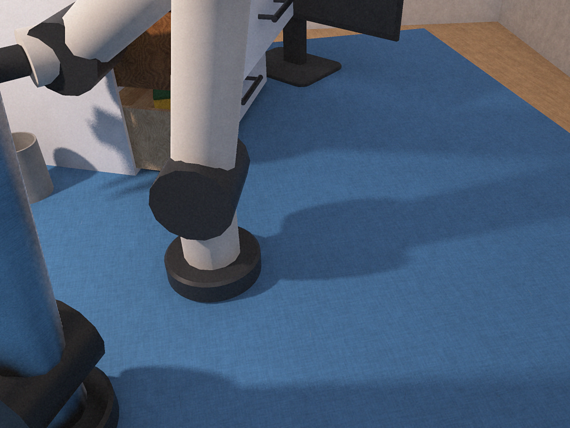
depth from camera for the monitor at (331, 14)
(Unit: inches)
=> 44.7 inches.
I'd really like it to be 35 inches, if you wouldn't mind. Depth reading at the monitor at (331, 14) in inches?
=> 44.7 inches.
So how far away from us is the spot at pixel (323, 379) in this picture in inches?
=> 22.3 inches.
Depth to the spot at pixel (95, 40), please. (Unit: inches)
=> 24.1 inches.
